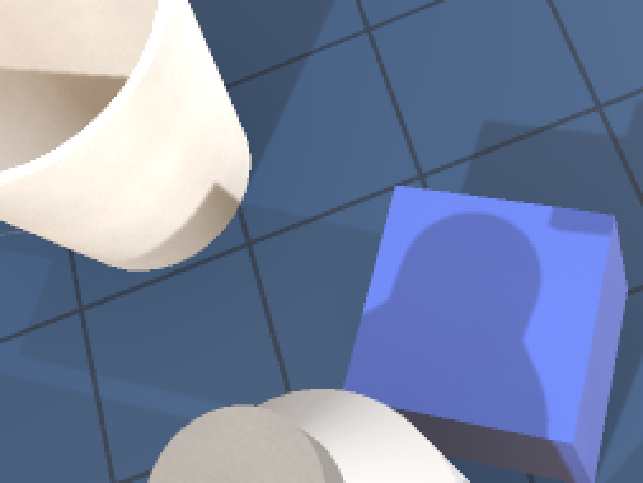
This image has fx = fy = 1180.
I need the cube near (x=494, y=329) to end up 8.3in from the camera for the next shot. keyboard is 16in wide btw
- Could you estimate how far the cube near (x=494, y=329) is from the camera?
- 10.7in.
